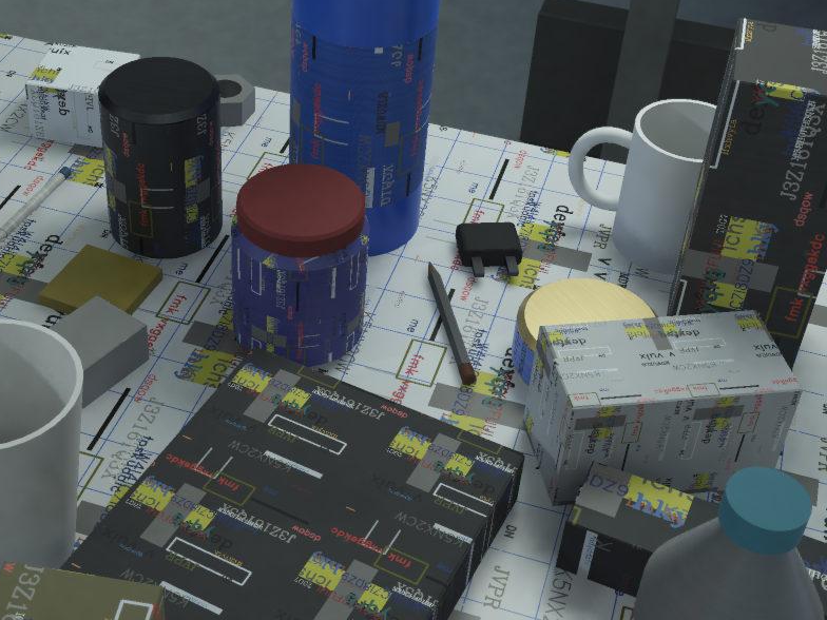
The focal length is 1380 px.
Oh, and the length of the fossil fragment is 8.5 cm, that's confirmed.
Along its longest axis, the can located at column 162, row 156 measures 12.6 cm.
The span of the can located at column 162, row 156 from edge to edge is 7.2 cm.
